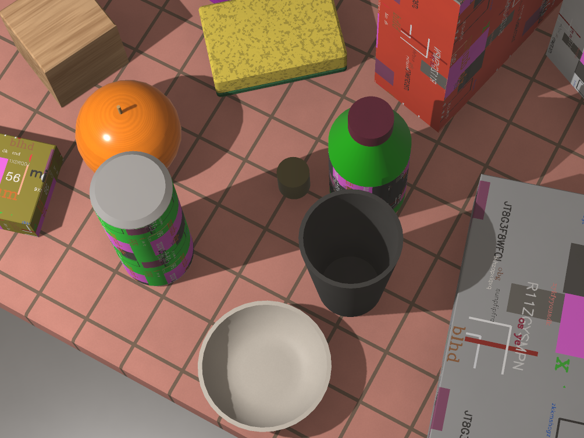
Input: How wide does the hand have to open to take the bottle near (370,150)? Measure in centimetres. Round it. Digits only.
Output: 5
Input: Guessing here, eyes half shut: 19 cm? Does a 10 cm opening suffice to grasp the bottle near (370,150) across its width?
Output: yep
